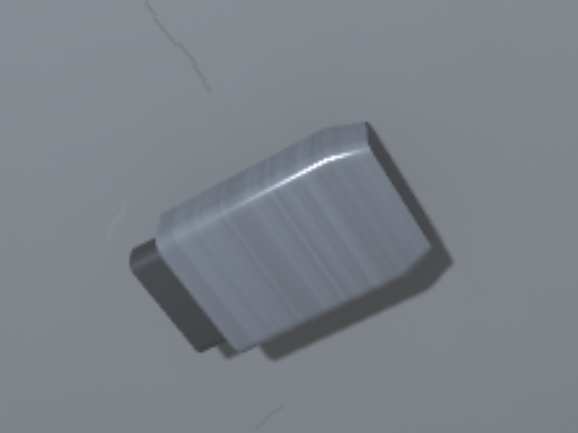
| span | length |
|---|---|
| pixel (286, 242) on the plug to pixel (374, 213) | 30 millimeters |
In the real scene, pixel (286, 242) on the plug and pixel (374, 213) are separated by 30 millimeters, point to point.
